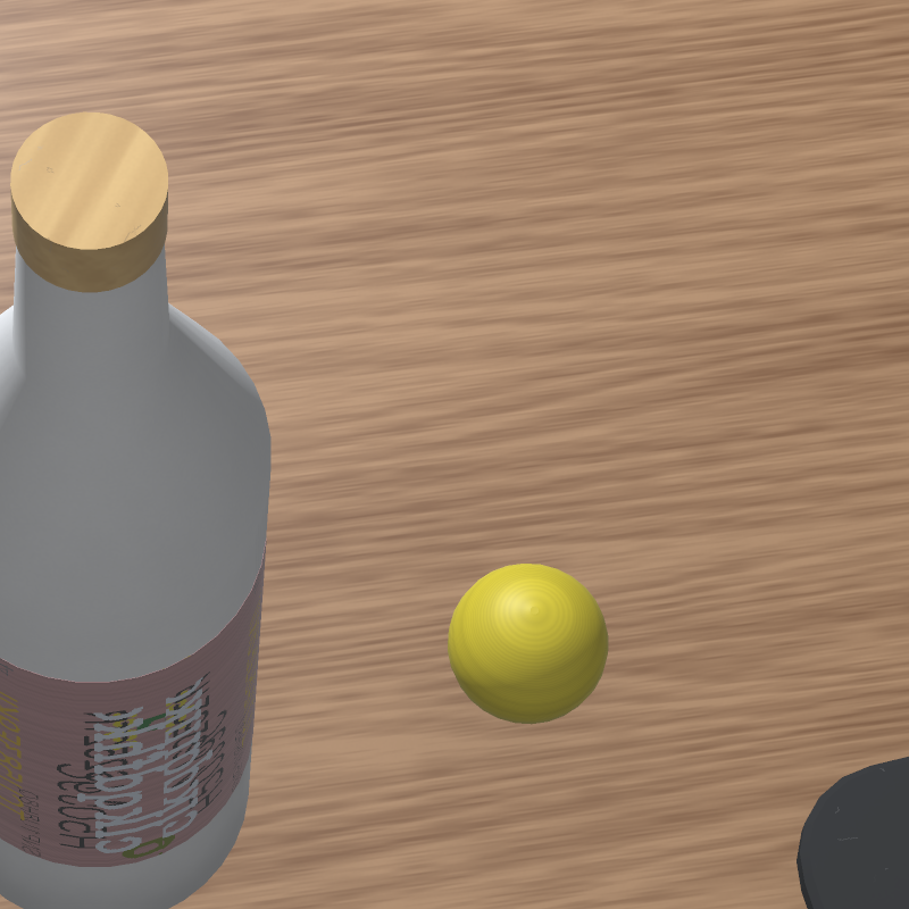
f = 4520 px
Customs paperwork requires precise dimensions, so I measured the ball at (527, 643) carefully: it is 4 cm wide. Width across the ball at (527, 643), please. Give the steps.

Actual size: about 4.0 cm (given)
No estimate is needed, so the answer is 4.0 cm.
